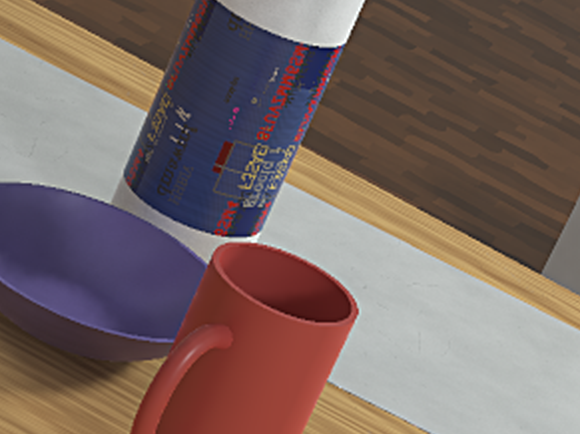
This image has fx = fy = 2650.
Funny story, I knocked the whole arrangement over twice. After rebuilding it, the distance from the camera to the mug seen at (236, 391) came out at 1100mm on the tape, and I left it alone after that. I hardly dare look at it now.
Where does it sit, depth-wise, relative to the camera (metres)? 1.1 meters, as you mentioned.
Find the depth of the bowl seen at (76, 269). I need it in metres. The depth is 1.295 meters.
